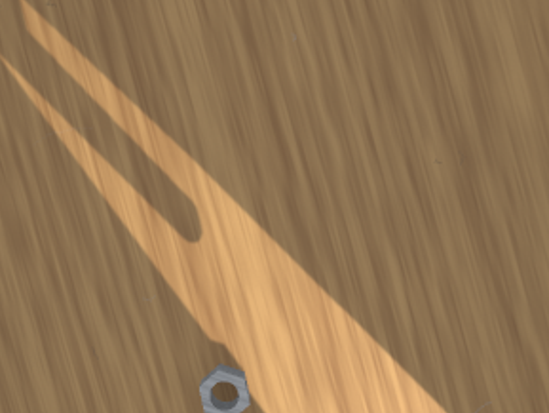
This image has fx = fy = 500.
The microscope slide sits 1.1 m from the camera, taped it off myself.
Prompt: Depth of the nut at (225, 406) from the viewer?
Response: 0.17 m

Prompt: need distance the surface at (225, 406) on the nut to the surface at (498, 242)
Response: 0.11 m

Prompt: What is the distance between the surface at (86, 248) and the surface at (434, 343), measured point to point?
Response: 0.128 m

